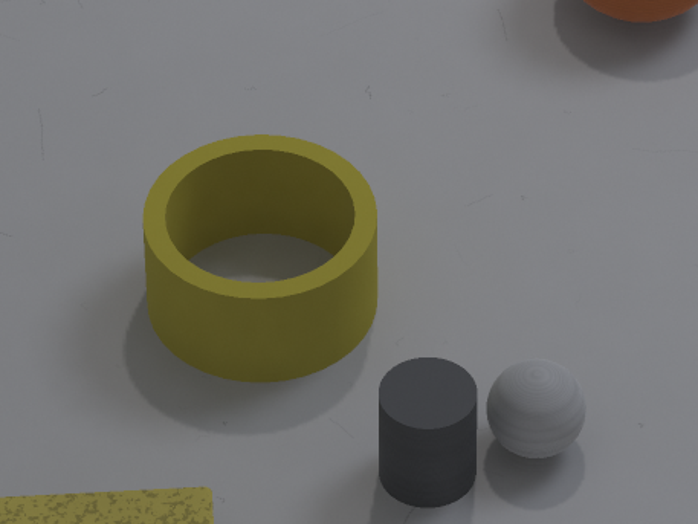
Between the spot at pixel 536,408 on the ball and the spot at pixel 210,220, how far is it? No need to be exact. 0.2 metres.
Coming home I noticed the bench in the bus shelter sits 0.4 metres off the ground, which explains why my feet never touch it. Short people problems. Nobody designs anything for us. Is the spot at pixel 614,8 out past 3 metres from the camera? Nope.
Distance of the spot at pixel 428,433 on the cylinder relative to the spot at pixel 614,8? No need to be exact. 0.3 metres.
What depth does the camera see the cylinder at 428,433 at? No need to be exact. 1.9 metres.
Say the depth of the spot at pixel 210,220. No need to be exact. 2 metres.
